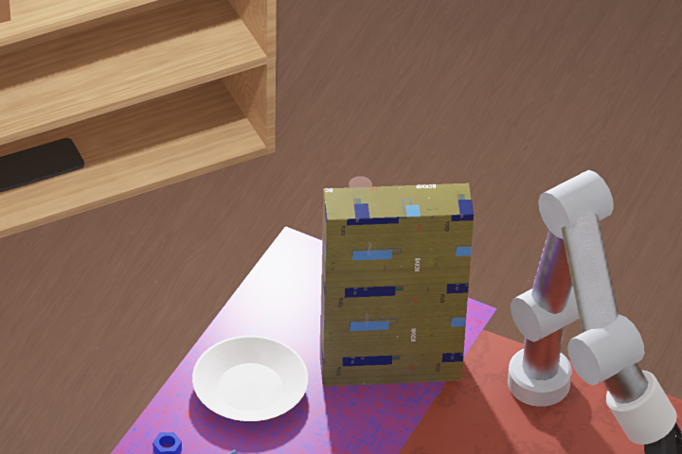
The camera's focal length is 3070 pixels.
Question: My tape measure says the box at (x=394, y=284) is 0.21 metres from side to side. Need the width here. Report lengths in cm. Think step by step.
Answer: Real size = 21.0 cm (from the question)
Answer: 21.0 cm
